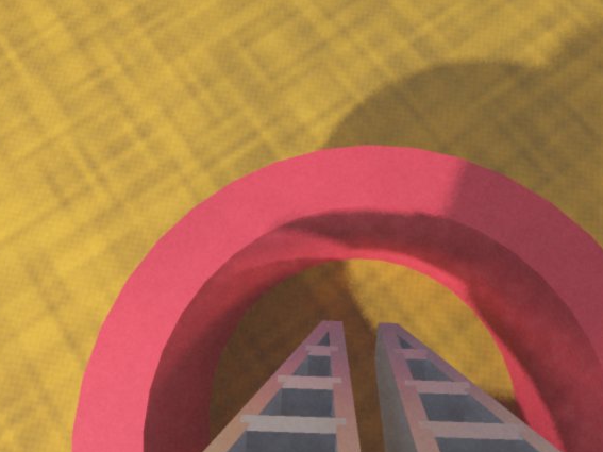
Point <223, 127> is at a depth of 0.153 m.
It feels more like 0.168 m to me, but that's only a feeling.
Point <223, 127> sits 0.153 m from the camera.
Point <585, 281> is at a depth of 0.088 m.
